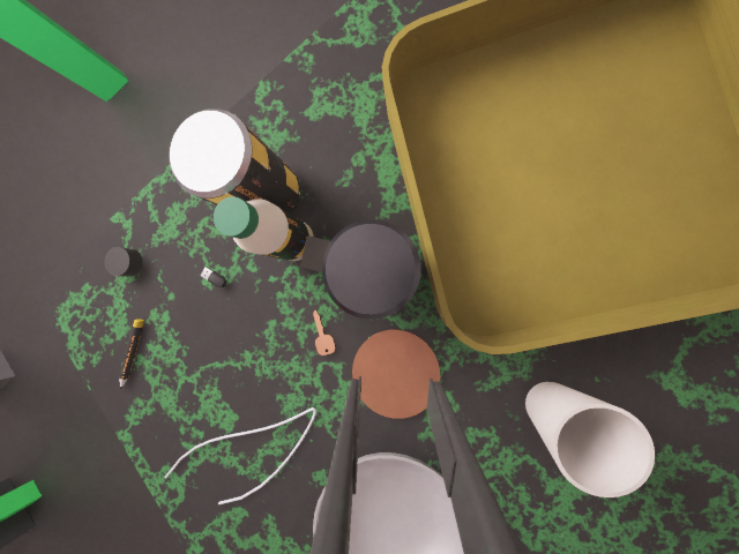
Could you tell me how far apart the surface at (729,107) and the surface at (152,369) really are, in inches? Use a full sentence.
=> The vector from the surface at (729,107) to the surface at (152,369) has a length of 26.5 inches.
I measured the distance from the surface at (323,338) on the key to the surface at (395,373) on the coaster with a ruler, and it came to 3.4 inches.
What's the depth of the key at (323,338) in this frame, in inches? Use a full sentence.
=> The range from the camera to the key at (323,338) is 12.5 inches.
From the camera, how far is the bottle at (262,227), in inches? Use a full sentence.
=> The camera sees the bottle at (262,227) at a depth of 9.1 inches.
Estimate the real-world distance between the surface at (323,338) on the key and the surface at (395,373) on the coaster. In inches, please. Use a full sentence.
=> Measured point to point, the surface at (323,338) on the key and the surface at (395,373) on the coaster are 3.4 inches apart.
